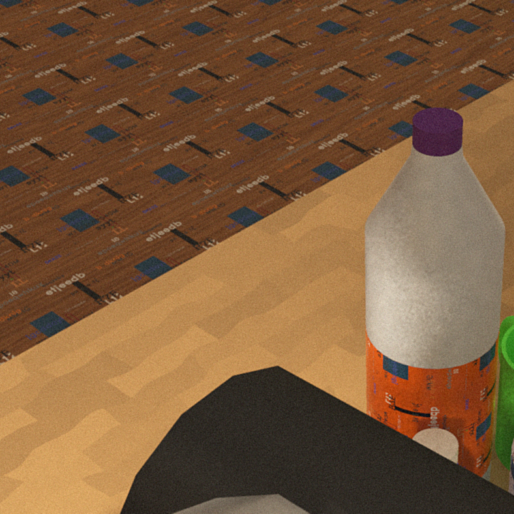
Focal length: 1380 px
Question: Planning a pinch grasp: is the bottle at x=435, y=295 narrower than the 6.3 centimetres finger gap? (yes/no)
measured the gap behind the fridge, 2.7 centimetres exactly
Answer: no

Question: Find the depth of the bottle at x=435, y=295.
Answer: approx. 84.2 centimetres

